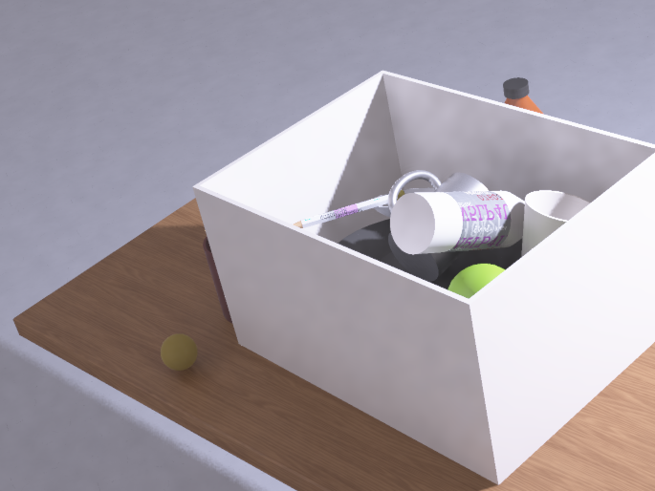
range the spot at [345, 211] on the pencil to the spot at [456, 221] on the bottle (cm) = 24.7
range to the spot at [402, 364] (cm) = 121.2
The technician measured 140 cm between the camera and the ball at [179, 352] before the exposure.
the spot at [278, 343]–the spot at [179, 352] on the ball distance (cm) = 11.8
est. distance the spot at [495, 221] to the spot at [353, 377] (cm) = 22.1
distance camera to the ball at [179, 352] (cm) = 140
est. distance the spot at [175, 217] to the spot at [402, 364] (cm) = 61.5
